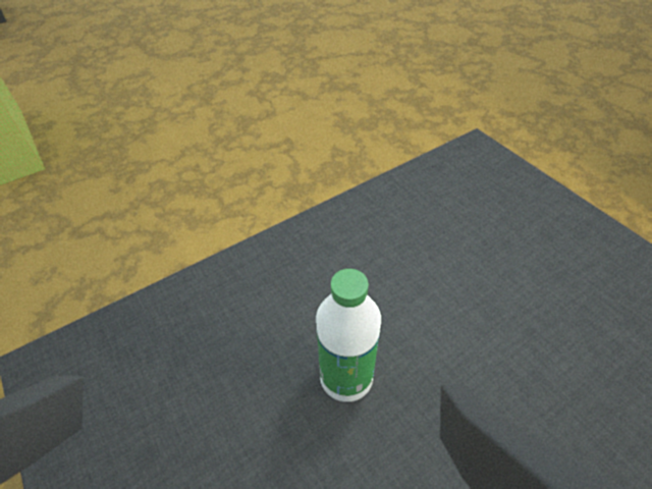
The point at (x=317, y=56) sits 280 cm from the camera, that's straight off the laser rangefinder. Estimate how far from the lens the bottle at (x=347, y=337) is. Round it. 46 cm from the camera.
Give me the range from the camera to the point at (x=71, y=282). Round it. That's 172 cm.
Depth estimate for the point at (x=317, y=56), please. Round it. It's 280 cm, as stated.
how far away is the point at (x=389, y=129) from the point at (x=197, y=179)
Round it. 98 cm
